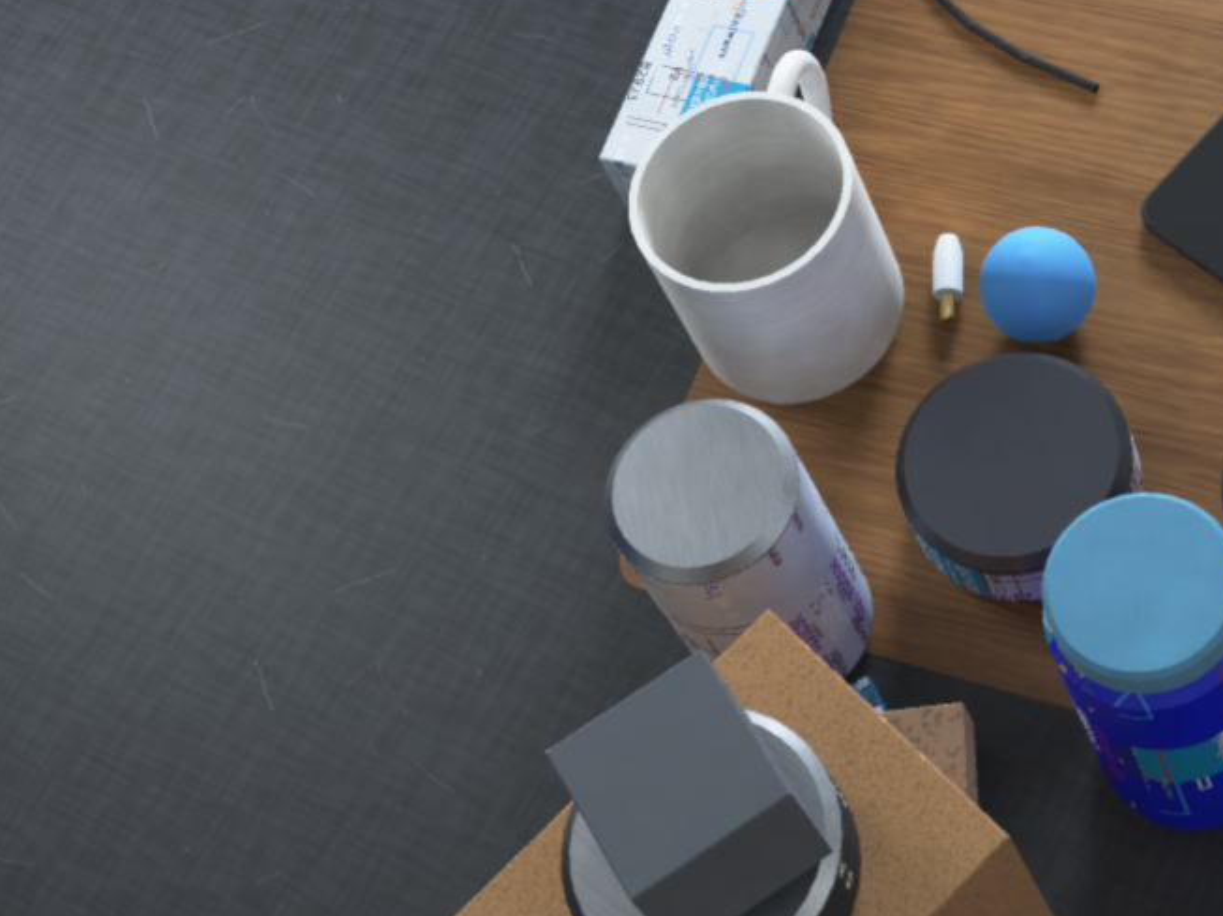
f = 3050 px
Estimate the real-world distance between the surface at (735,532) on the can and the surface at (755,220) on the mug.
8.5 inches
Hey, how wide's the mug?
3.1 inches
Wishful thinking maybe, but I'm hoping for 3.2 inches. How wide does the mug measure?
3.1 inches
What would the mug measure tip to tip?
4.7 inches
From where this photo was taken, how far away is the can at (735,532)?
38.7 inches
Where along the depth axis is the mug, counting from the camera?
46.4 inches
